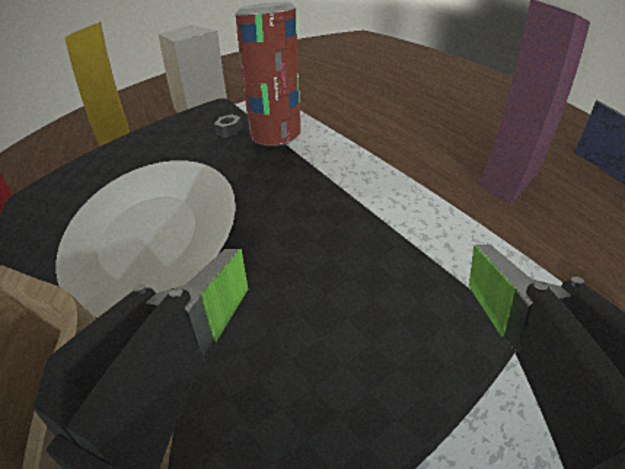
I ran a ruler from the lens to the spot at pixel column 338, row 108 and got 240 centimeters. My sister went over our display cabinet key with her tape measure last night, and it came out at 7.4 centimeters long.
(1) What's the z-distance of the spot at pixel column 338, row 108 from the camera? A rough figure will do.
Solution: 240 centimeters.
